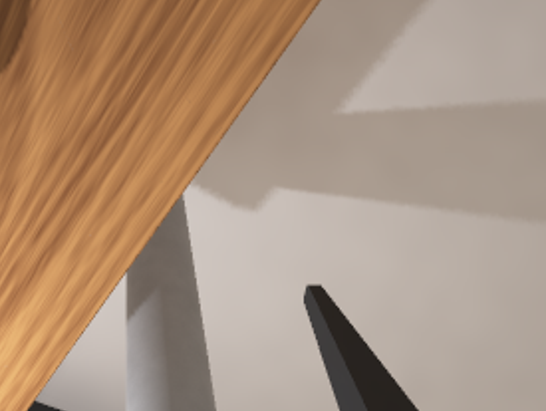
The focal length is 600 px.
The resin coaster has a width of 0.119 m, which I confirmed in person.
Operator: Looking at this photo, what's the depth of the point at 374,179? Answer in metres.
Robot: 1.192
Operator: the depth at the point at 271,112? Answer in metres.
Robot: 1.072
